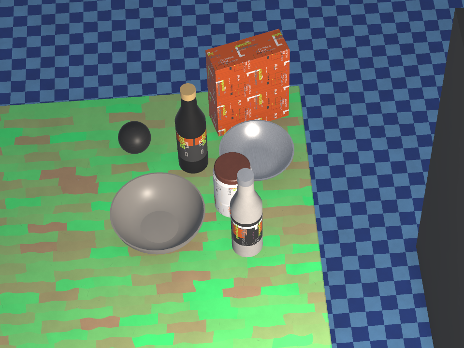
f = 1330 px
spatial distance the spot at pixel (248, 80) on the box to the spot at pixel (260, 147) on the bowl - 0.5 ft.
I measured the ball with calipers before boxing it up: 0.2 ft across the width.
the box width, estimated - 0.5 ft.
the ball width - 0.2 ft.
